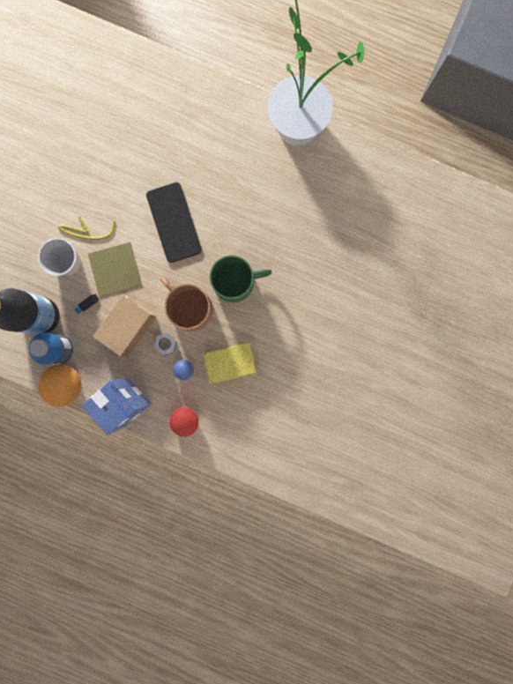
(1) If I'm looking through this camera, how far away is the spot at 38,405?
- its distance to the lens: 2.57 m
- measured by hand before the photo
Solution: 2.57 m
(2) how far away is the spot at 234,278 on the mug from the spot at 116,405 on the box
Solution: 0.37 m
